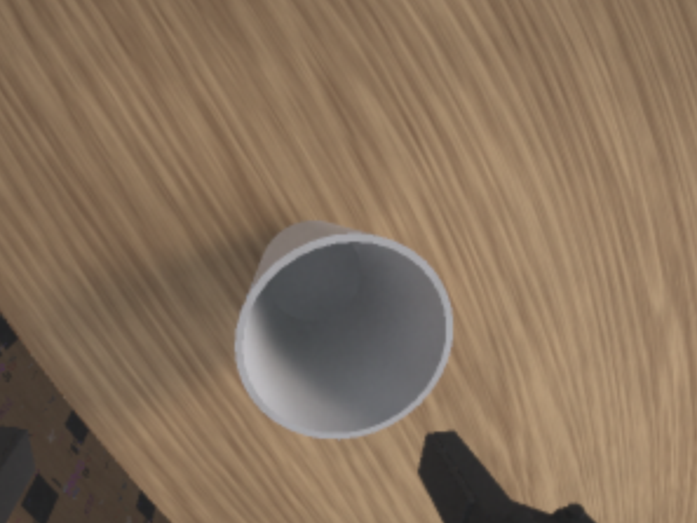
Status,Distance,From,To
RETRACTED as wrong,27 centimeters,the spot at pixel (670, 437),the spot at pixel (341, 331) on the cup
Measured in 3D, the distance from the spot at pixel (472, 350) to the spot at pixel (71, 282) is 25.1 centimeters.
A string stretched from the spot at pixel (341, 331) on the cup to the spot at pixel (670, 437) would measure 36.2 centimeters.
